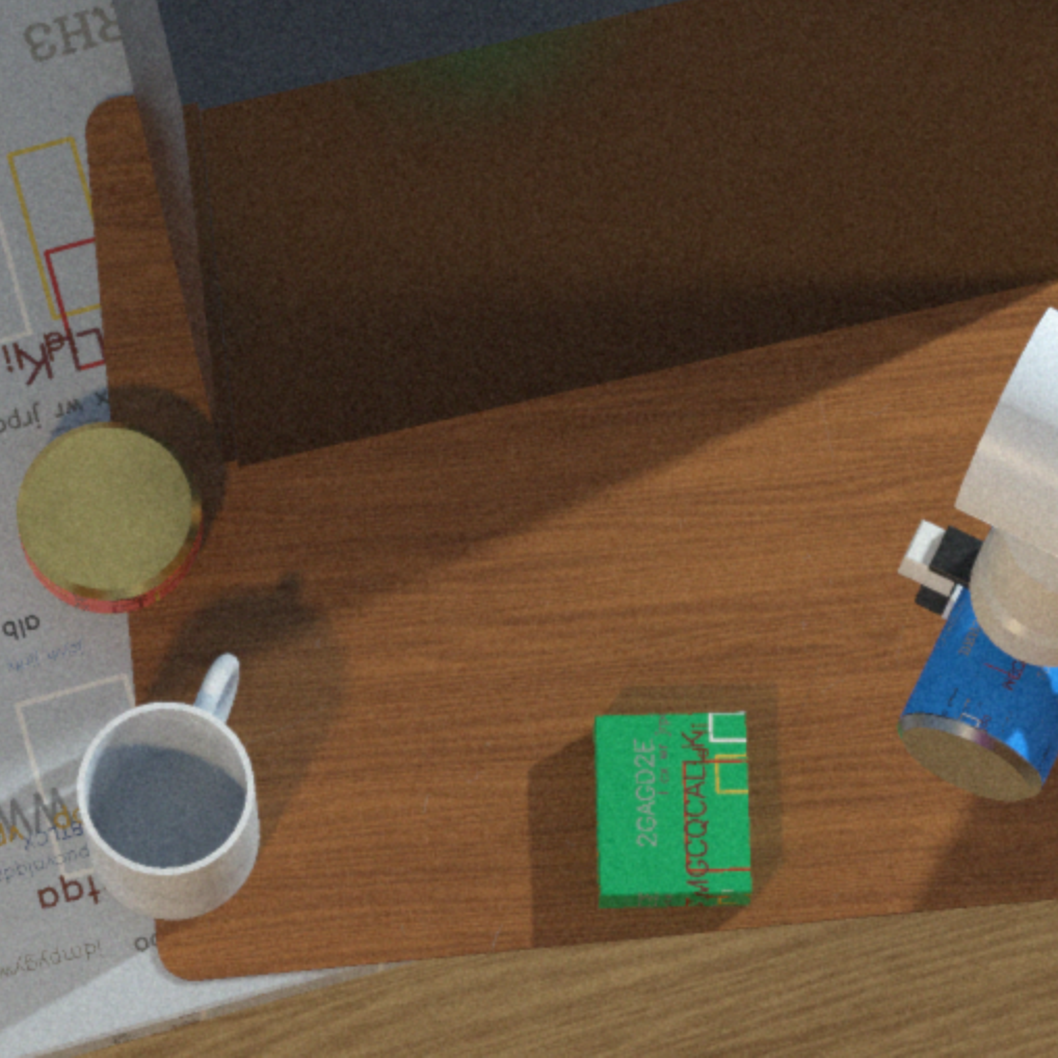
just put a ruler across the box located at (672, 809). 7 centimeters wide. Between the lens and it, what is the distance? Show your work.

Physical size ≈ 7.0 cm, as given
Edges: (598, 812), (747, 808)
Size in pixels = √((747 - 598)² + (812 - 808)²) = 149 px
Focal length ≈ 8220 px
Distance from the camera = focal length · physical size / size in pixels = 8220 · 7.0 / 149 = 386.2 cm
